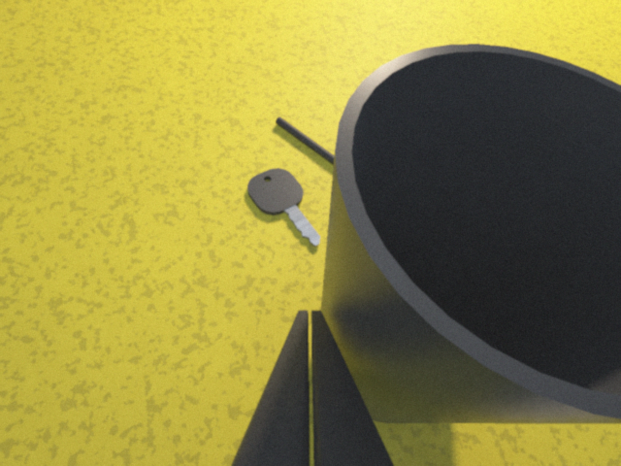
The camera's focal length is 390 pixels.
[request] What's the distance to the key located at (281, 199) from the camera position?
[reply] roughly 199 mm
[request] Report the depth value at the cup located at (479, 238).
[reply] roughly 134 mm
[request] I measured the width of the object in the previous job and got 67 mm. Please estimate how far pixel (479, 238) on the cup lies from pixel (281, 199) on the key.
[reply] roughly 99 mm
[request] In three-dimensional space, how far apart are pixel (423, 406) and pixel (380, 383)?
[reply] roughly 11 mm
